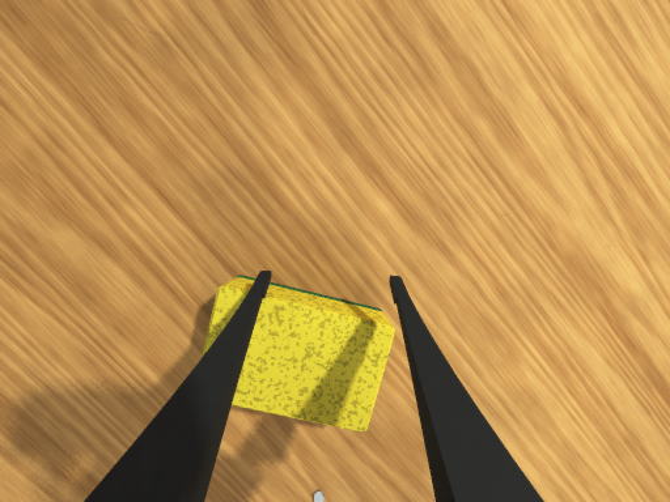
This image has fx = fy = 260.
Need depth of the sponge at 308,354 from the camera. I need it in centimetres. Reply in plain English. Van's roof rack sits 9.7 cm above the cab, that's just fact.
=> Approximately 15.6 cm.
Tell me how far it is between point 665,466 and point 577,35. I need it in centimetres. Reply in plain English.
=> Close to 34.5 cm.
